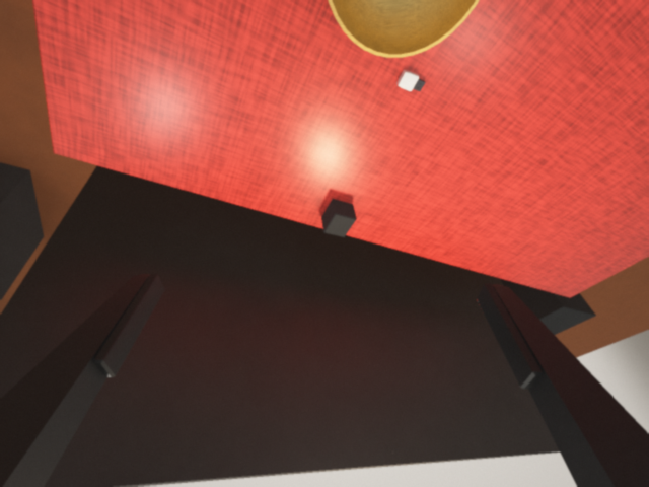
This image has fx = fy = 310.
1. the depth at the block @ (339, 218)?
482 millimetres
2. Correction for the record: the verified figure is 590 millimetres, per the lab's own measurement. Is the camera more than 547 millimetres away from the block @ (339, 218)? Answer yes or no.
yes
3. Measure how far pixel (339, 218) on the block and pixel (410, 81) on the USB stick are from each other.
255 millimetres
